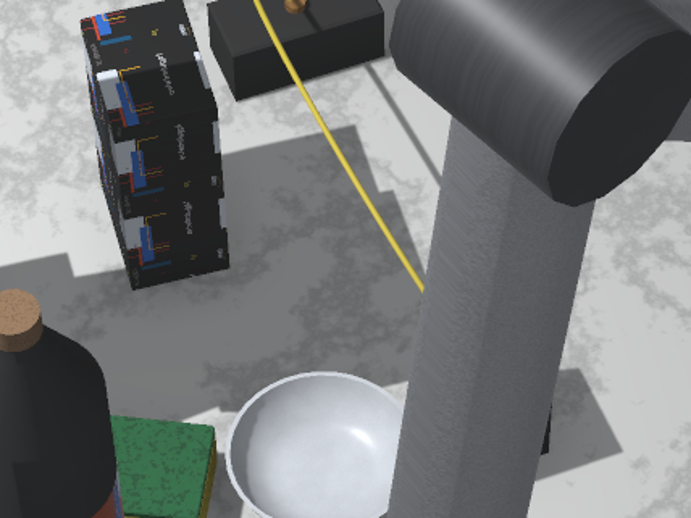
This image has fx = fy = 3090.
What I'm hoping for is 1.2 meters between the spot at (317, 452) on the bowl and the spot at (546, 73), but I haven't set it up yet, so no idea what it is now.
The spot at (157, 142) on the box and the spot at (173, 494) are 0.2 meters apart.
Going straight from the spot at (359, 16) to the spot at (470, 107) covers 0.8 meters.
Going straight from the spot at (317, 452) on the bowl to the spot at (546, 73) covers 0.7 meters.
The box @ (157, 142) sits 1.9 meters from the camera.
